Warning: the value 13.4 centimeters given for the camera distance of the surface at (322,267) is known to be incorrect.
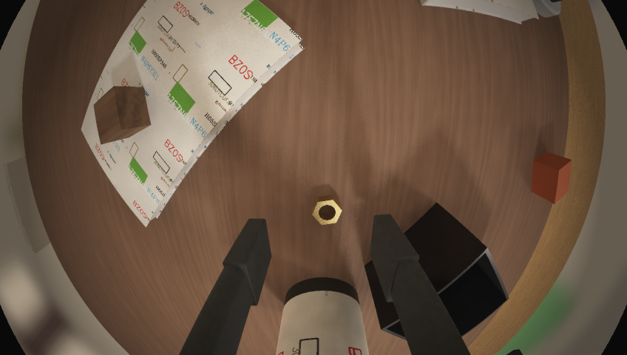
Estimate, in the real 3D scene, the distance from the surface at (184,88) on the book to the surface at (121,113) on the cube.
roughly 4.1 centimeters
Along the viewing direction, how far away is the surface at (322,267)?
About 15.1 centimeters from the camera.
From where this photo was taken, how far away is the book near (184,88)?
It's roughly 9.8 centimeters from the lens.
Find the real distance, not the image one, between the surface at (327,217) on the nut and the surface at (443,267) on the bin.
About 7.8 centimeters apart.
